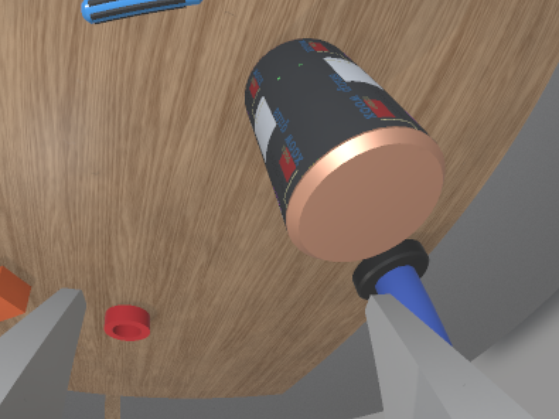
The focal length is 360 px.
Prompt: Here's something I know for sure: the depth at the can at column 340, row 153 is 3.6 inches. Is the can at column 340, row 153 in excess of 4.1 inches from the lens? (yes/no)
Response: no

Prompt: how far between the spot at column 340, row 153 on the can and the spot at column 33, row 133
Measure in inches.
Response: 5.8 inches

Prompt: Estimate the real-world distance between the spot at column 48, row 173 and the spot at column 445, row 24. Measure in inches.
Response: 8.8 inches

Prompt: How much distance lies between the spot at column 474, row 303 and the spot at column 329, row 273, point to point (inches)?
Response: 76.5 inches

